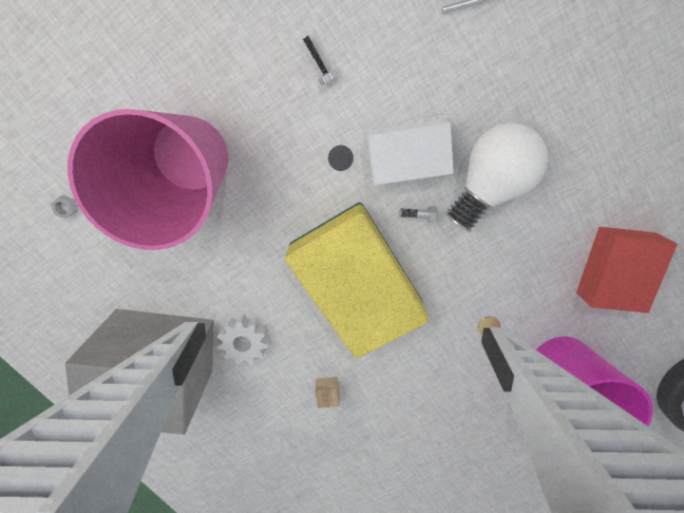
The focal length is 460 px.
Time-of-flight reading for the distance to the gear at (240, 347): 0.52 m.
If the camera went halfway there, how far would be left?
0.26 m
